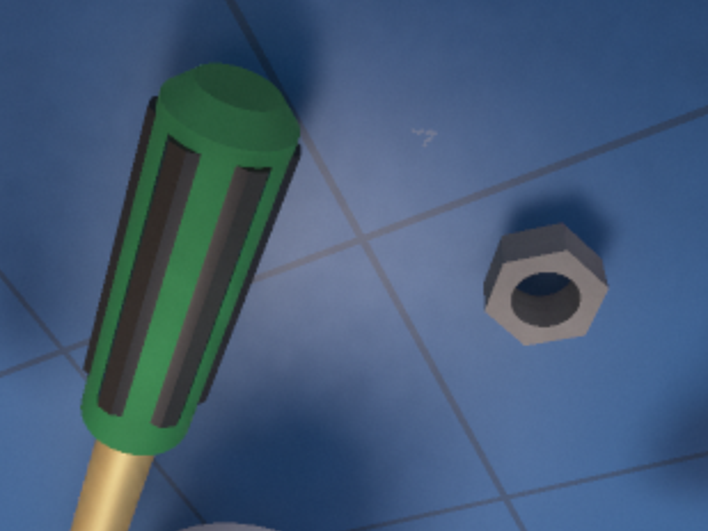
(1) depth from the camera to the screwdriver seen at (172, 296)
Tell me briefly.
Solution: Roughly 97 mm from the viewpoint.
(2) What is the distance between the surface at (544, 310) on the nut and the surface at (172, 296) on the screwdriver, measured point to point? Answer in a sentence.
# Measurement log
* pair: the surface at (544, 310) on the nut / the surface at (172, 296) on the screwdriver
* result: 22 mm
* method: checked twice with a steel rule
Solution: It comes to 22 mm.
